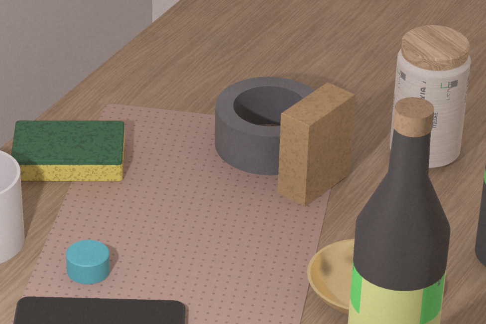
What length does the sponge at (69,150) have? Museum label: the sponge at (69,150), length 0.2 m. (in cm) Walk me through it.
Real span = 20.0 cm (your figure)
Answer: 20.0 cm
